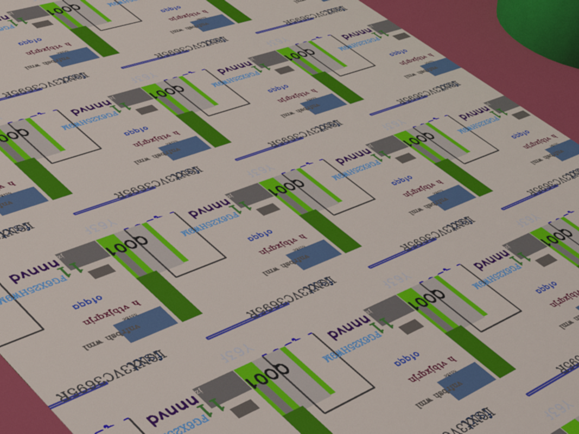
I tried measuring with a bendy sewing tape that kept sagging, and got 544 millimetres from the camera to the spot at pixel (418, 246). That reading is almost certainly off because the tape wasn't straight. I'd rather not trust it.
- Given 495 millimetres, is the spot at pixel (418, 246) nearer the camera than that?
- yes
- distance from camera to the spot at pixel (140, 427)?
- ~290 millimetres
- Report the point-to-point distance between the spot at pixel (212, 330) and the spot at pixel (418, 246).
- ~72 millimetres
